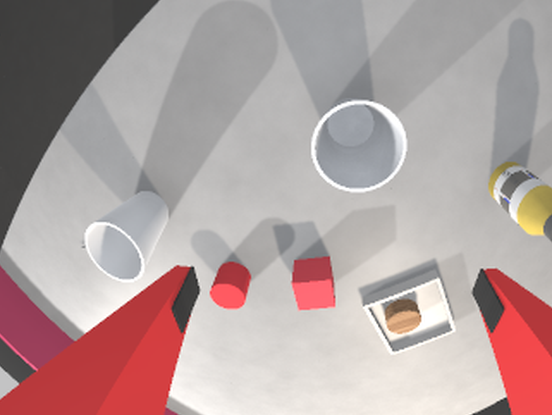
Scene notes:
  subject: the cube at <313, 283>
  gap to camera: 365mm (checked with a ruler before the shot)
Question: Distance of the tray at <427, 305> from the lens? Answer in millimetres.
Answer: 422mm

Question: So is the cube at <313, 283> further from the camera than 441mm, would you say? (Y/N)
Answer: N

